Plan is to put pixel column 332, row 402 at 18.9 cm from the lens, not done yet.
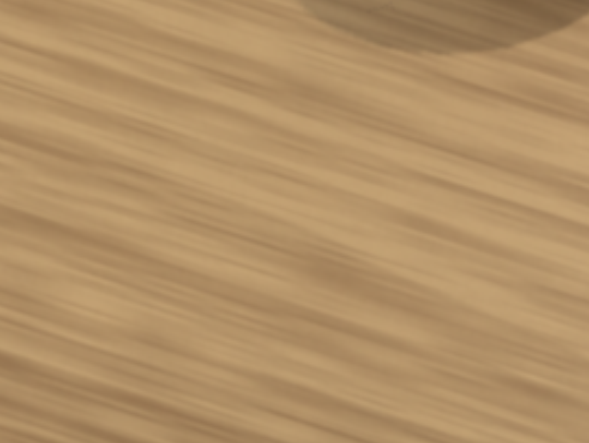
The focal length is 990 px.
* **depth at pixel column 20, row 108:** 16.3 cm.
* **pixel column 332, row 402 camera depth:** 16.4 cm.
